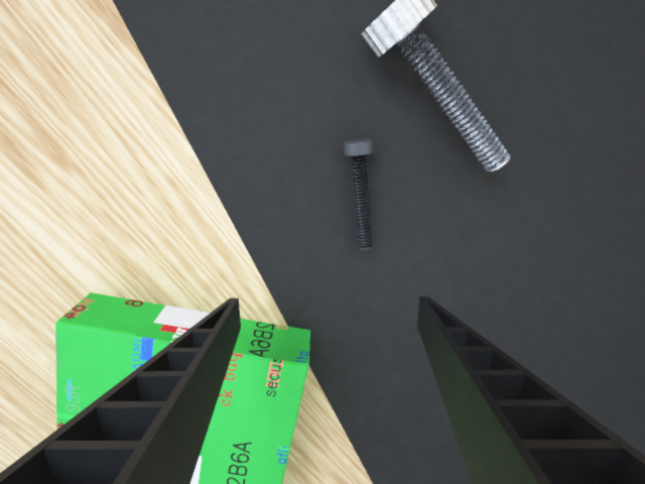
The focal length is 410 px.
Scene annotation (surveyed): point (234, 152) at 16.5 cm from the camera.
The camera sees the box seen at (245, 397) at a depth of 17.1 cm.
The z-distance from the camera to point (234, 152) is 16.5 cm.
